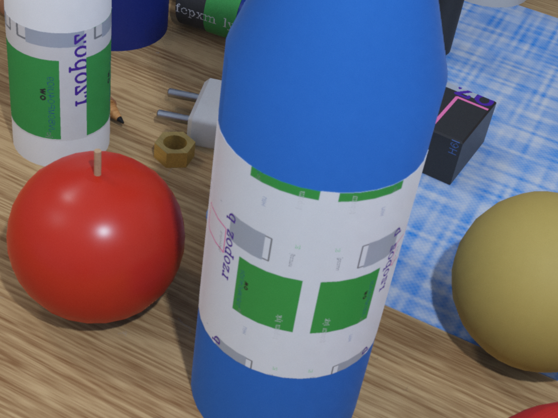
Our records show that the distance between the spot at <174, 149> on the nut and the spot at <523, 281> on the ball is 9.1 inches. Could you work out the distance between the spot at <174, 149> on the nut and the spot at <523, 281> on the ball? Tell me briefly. Based on your figure, 9.1 inches.
